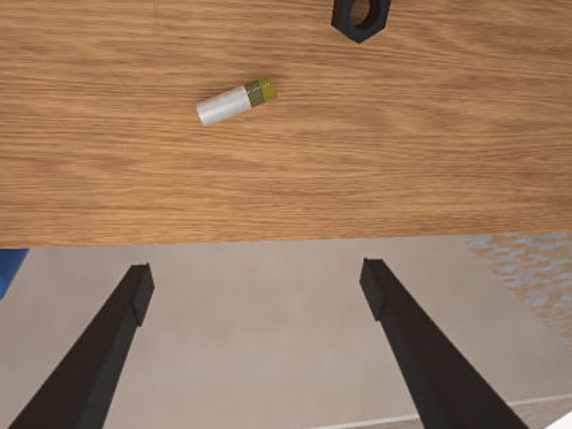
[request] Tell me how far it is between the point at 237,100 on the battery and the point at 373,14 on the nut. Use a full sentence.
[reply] Between the point at 237,100 on the battery and the point at 373,14 on the nut, the distance is 129 mm.
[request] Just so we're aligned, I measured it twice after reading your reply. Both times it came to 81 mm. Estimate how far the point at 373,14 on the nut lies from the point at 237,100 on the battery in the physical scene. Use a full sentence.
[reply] Measured point to point, the point at 237,100 on the battery and the point at 373,14 on the nut are 81 mm apart.
